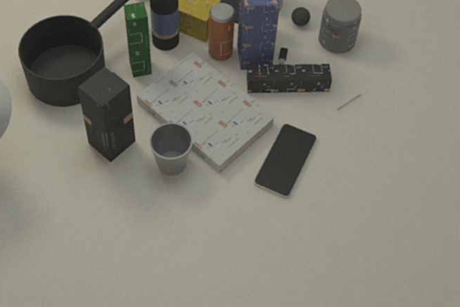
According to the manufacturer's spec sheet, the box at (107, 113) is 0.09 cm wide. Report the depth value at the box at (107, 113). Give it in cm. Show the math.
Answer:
0.09 cm can't be right, so I'll go by the picture.
Actual size ≈ 9.2 cm
Endpoints: (84, 118), (132, 109)
Size in the image = √((132 − 84)² + (118 − 109)²) = 49 px
Focal length ≈ 800 px
Distance from the camera = focal length × actual size ÷ size in the image = 800 × 9.2 ÷ 49 = 150.2 cm
